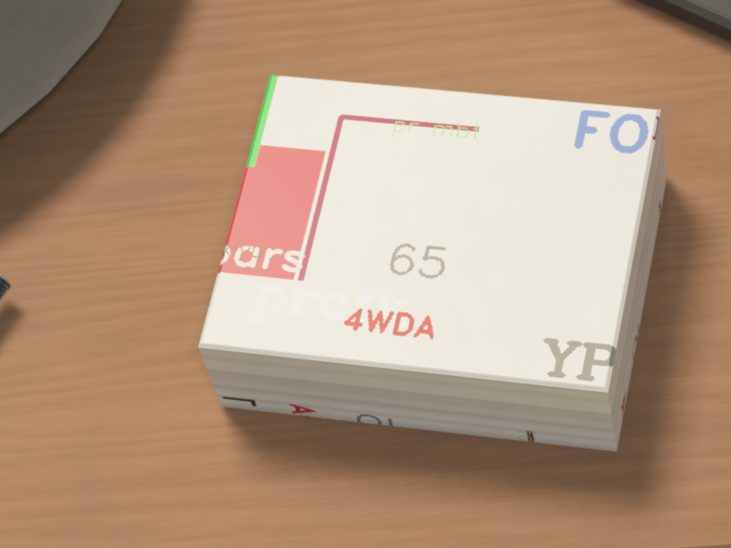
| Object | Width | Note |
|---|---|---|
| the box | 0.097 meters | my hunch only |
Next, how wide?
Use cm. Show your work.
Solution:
Distance from the camera ≈ 64.8 cm
Edge pixels: (228, 233), (648, 281)
Size in pixels = √((648 - 228)² + (281 - 233)²) = 423 px
Focal length ≈ 2940 px
Actual size = distance from the camera · size in pixels / focal length = 64.8 · 423 / 2940 = 9.3 cm
